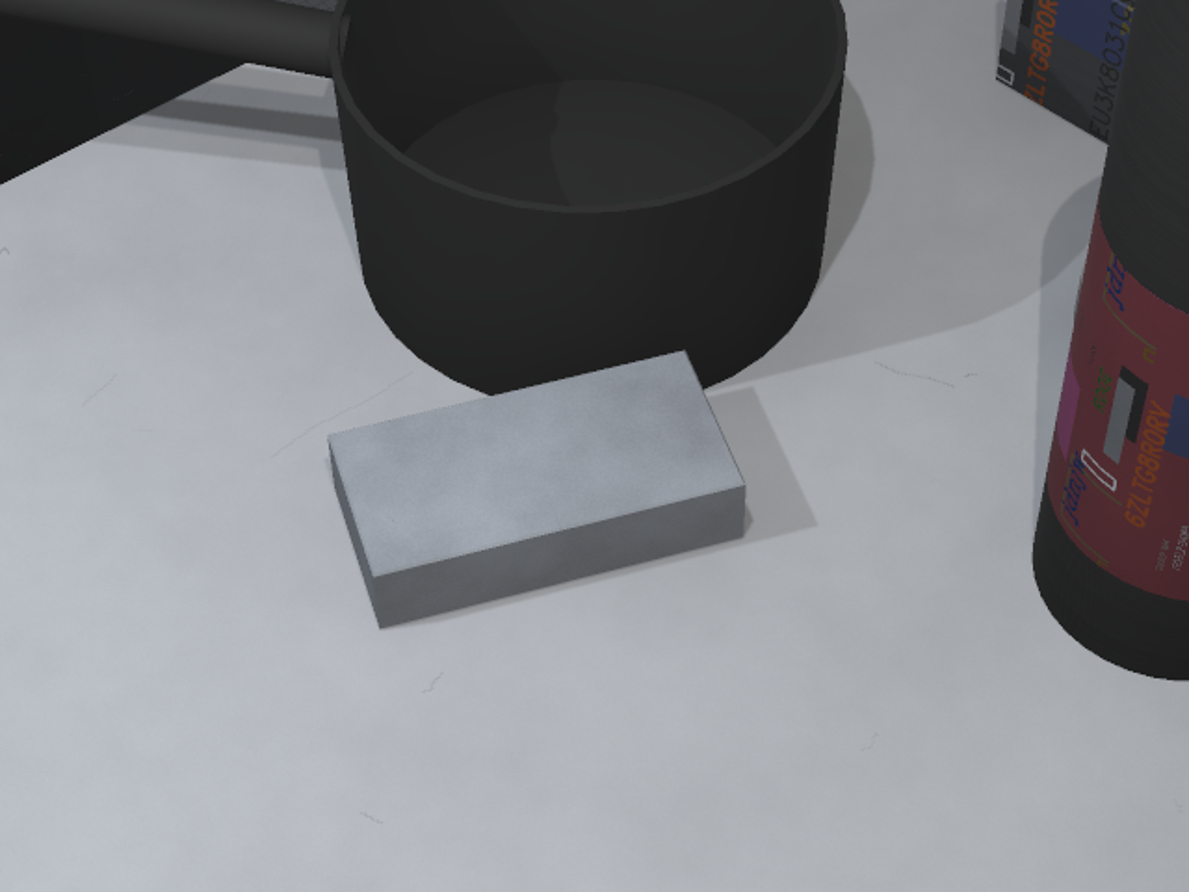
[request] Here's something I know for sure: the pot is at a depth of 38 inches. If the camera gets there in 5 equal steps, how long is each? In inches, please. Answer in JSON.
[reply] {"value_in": 7.6}
